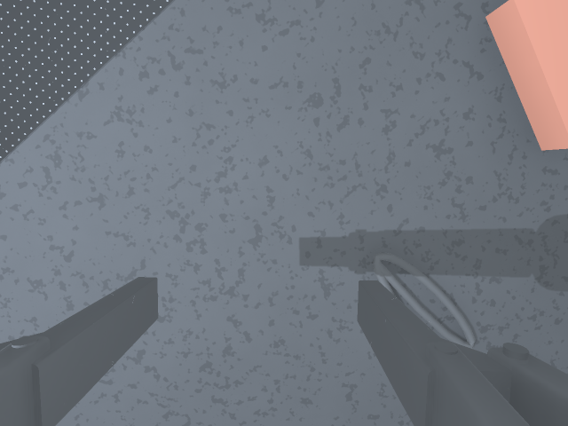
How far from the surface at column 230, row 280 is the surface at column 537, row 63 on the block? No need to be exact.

23 cm

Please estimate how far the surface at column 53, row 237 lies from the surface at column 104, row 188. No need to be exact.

5 cm

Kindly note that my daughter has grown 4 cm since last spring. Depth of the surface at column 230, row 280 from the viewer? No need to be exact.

22 cm

